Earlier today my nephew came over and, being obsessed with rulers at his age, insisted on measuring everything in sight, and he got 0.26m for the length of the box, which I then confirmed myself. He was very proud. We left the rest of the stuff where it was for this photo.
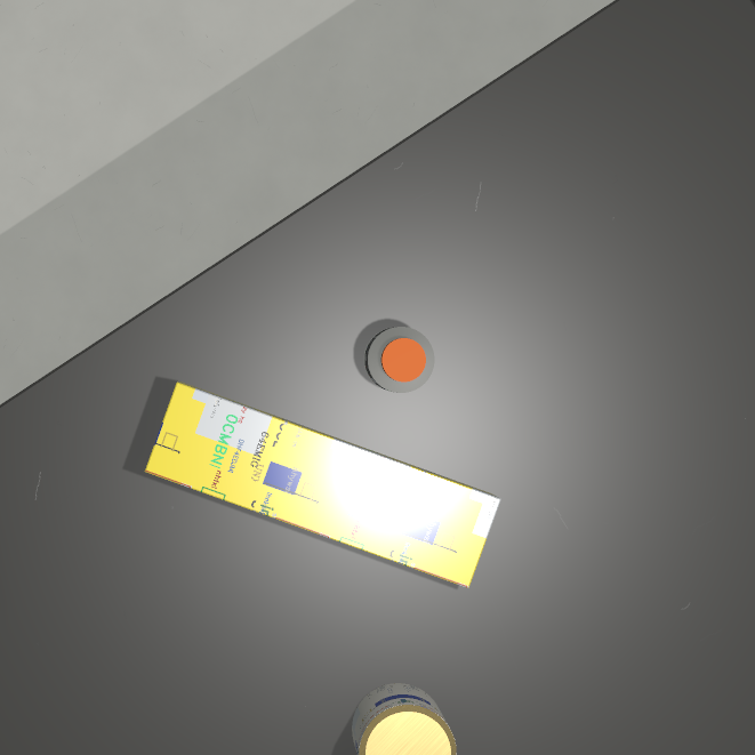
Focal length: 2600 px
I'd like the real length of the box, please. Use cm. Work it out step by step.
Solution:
Actual size ≈ 26.0 cm (given)
No estimate is needed, so the answer is 26.0 cm.
